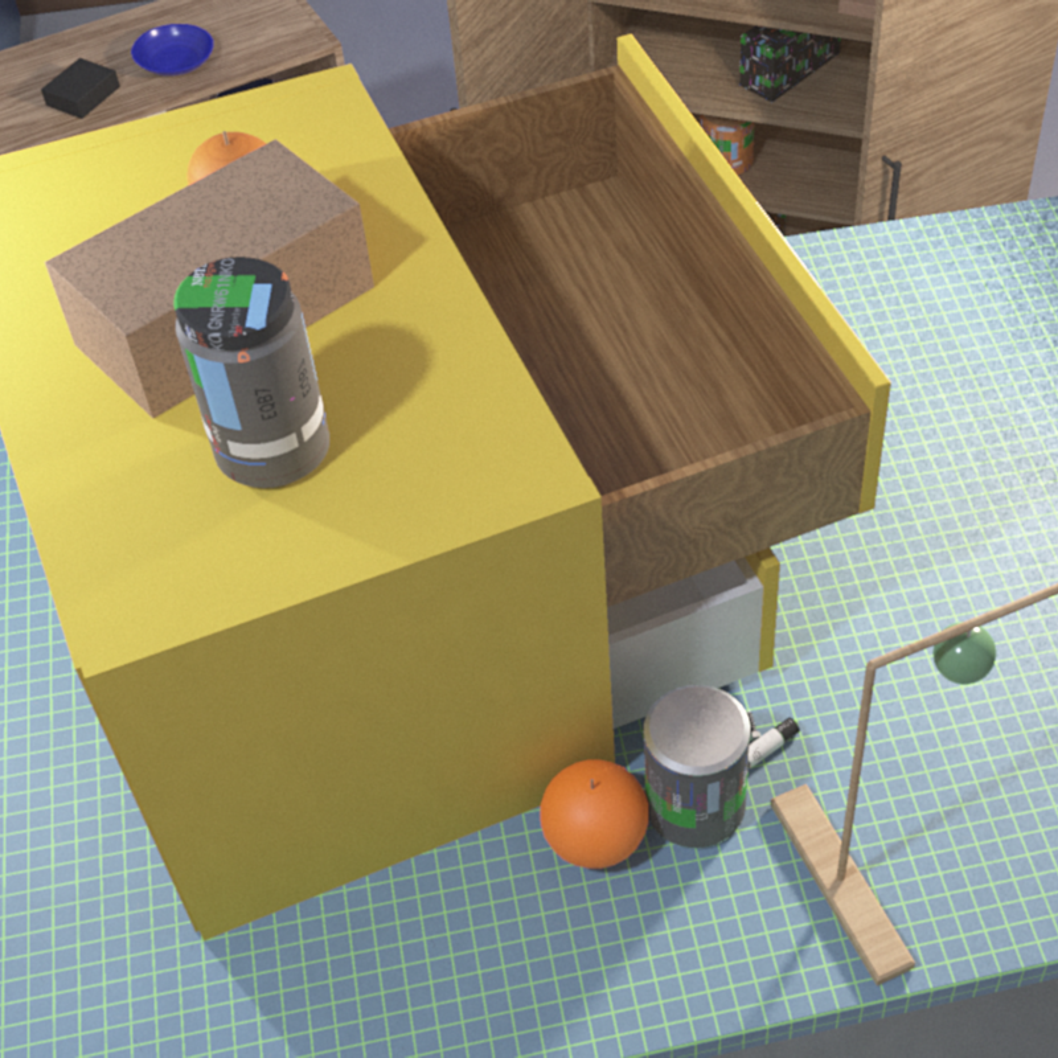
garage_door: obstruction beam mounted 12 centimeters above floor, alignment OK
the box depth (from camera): 113 centimeters
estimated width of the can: 7 centimeters
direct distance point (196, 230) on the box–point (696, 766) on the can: 48 centimeters
